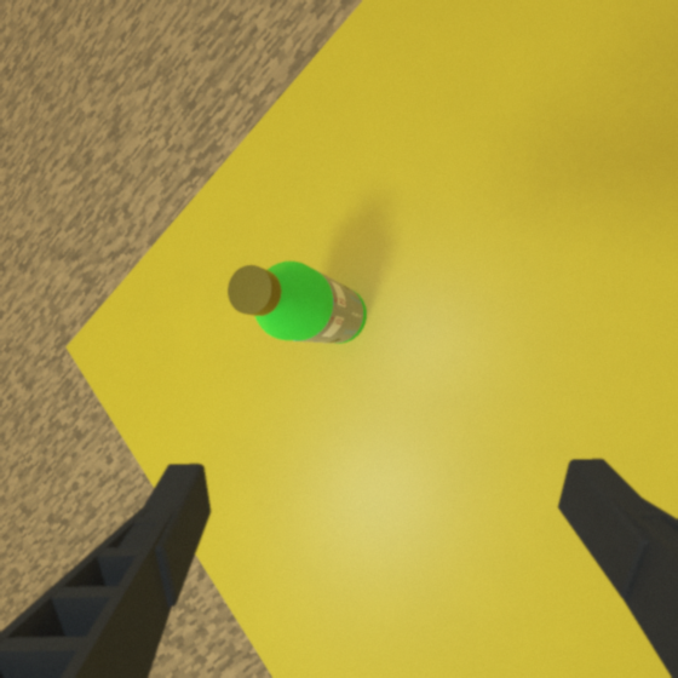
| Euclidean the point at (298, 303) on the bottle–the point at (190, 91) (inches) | 56.5 |
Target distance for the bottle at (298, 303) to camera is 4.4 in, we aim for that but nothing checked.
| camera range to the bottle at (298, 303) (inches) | 10.2 |
